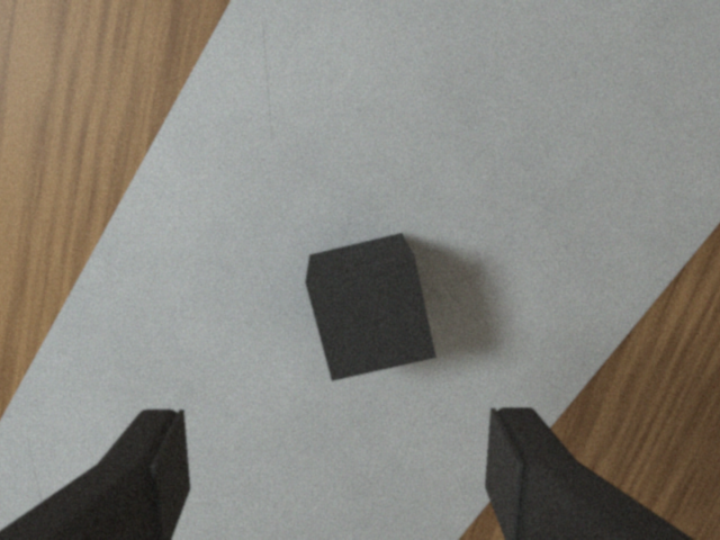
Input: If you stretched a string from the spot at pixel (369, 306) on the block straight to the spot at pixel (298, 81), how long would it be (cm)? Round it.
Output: approx 10 cm
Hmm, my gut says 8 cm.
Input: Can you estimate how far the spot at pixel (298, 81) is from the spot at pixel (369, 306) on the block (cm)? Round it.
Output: Close to 10 cm.
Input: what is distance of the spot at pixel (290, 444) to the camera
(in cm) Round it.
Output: About 28 cm from the camera.
